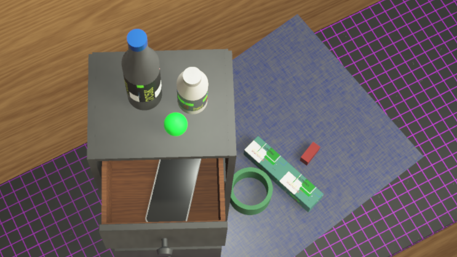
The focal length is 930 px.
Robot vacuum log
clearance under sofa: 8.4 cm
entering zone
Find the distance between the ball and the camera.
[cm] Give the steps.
Actual size ≈ 3.8 cm
Edge pixels: (167, 132), (183, 116)
Size in the image = sqrt((183 - 167)^2 + (132 - 116)^2) = 23 px
Depth = focal length * actual size / size in the image = 930 * 3.8 / 23 = 153.7 cm
